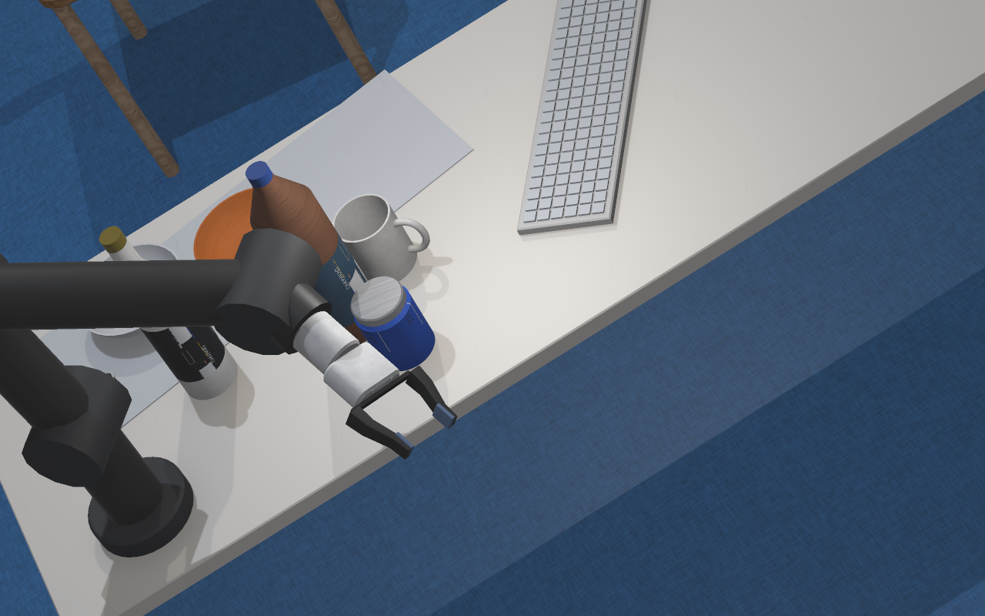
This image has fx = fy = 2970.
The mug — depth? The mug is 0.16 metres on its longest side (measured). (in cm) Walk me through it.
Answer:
Real size = 16.0 cm (from the question)
Edges: (338, 212), (413, 266)
Size in pixels = sqrt((413 - 338)^2 + (266 - 212)^2) = 92 px
Distance = focal length * real size / size in pixels = 2970 * 16.0 / 92 = 516.5 cm
